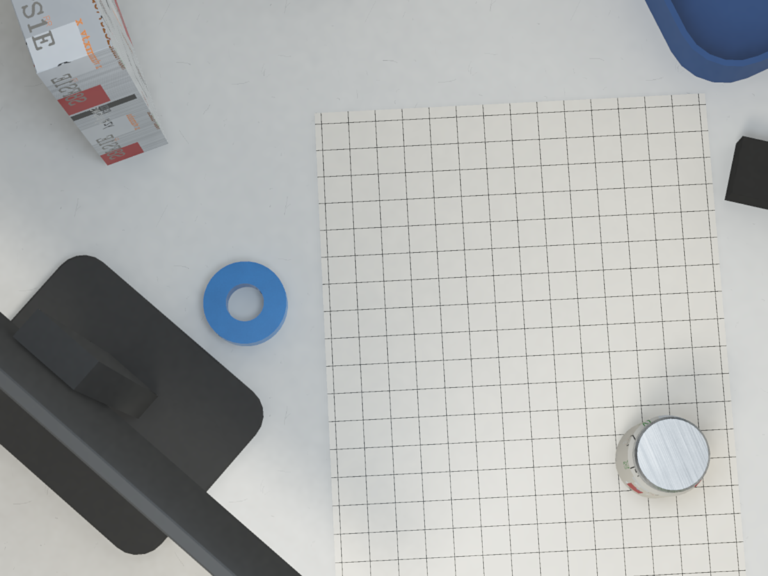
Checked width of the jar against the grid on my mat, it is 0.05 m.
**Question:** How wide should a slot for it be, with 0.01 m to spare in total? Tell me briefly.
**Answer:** That comes to 0.06 m.

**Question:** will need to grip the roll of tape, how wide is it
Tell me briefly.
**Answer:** 0.06 m

